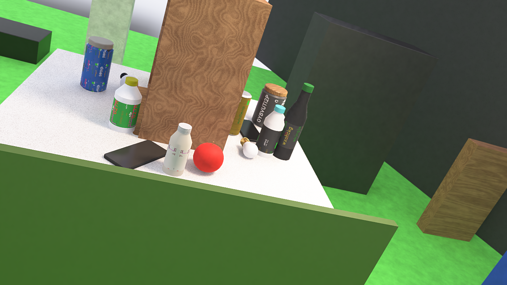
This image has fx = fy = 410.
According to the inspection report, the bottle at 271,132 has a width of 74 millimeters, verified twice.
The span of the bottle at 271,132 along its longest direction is 211 millimeters.
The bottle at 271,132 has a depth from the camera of 1543 millimeters.
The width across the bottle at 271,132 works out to 74 millimeters.
